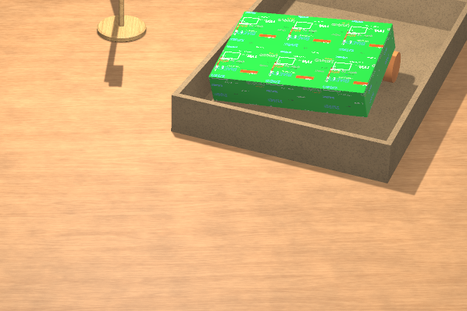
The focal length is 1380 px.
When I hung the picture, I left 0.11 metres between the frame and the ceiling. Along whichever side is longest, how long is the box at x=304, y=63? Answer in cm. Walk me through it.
Distance ≈ 255.3 cm
Opposite edges: (222, 53), (385, 71)
Apparent size = √((385 − 222)² + (71 − 53)²) = 164 px
Real size = distance × apparent size ÷ focal length = 255.3 × 164 ÷ 1380 = 30.3 cm
